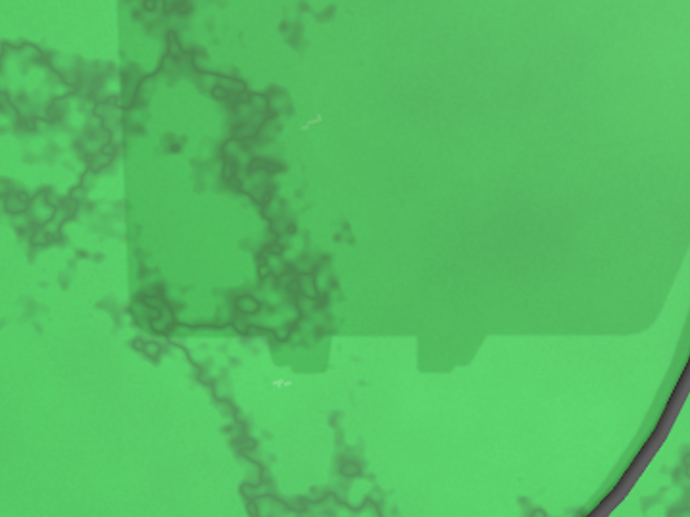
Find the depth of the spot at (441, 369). 21.1 centimetres
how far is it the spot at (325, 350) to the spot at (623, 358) 6.1 centimetres
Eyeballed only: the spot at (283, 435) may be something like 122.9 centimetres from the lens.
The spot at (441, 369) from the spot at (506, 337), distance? 1.5 centimetres
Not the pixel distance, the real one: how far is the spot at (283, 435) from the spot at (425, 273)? 4.5 centimetres
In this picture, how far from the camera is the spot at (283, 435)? 21.4 centimetres
